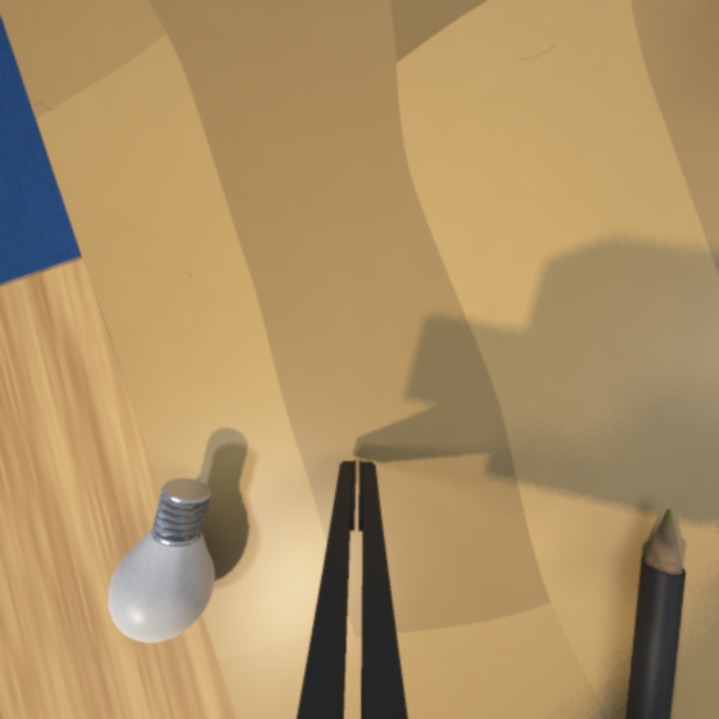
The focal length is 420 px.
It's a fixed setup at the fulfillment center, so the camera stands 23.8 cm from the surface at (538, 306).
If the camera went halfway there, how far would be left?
11.9 cm.
